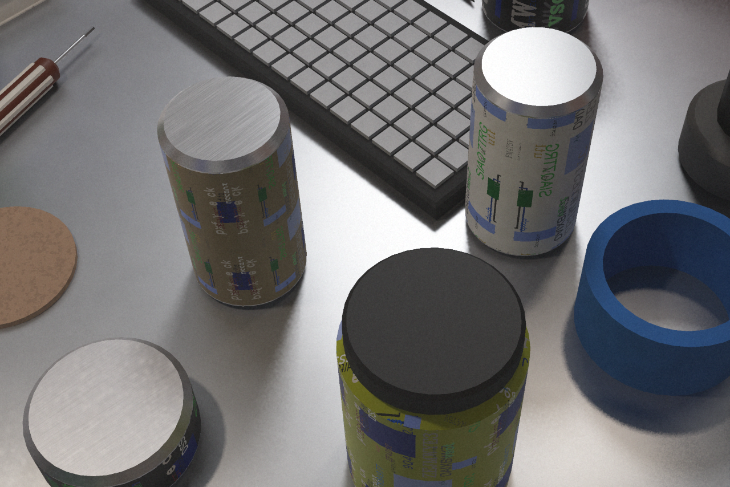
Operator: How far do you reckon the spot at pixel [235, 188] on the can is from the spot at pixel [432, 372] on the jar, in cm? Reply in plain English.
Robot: About 15.3 centimeters, straight-line.
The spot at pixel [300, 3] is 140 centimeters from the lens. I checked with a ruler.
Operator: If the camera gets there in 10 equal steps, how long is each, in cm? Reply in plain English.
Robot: It works out to 14 centimeters.
